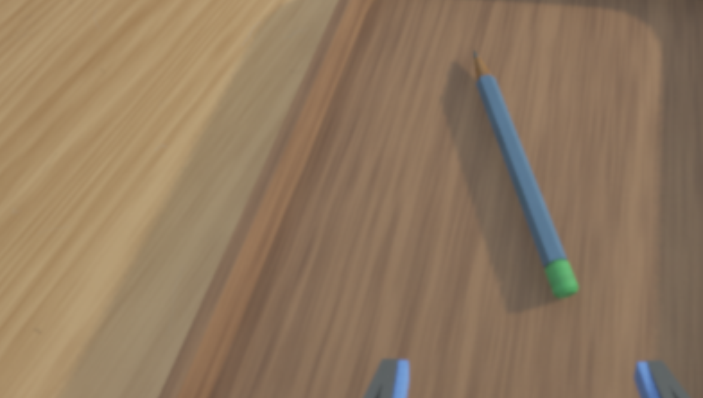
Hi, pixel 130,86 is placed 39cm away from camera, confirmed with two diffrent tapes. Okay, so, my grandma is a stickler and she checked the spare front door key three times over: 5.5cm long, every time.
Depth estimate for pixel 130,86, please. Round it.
39cm
